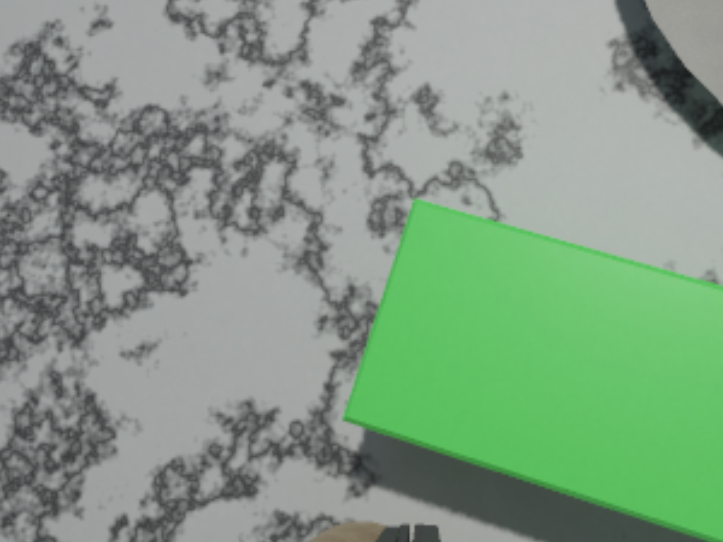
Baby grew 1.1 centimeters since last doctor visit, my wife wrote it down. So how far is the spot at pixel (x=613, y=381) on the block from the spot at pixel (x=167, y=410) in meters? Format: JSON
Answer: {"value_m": 0.152}
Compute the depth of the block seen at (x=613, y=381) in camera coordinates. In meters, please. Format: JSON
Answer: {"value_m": 0.194}
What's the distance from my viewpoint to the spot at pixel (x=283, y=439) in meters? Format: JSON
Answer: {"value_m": 0.267}
